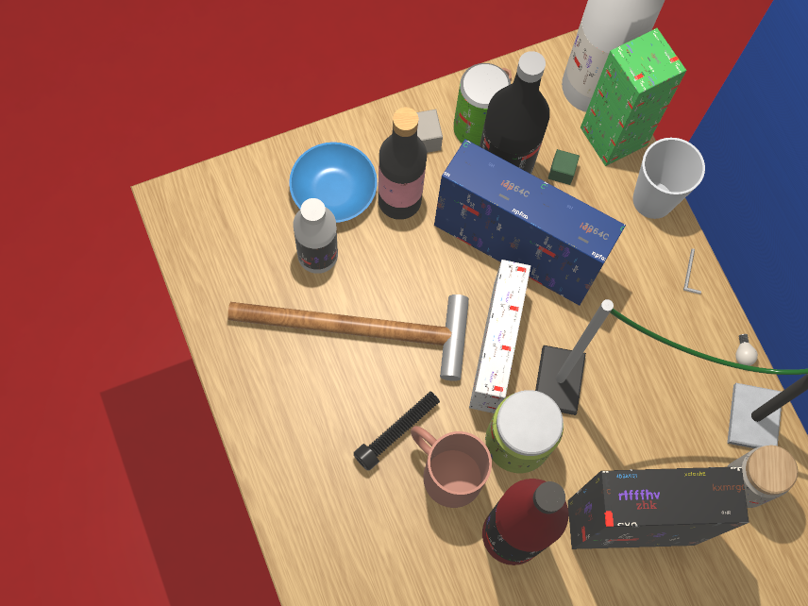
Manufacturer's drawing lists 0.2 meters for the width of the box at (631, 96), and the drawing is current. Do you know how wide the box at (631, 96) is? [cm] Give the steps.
Actual size = 20.0 cm (from the question)
So the width is 20.0 cm.
